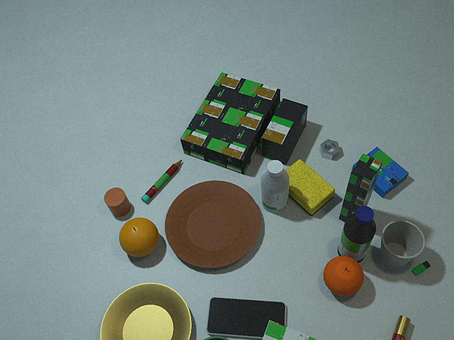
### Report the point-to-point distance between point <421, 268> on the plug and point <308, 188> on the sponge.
It's about 262 millimetres.

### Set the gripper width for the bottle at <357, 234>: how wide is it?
Probably around 52 millimetres.

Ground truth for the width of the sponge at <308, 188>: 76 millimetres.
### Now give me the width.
76 millimetres

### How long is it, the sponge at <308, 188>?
111 millimetres end to end.

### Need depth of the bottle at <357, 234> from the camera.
846 millimetres.

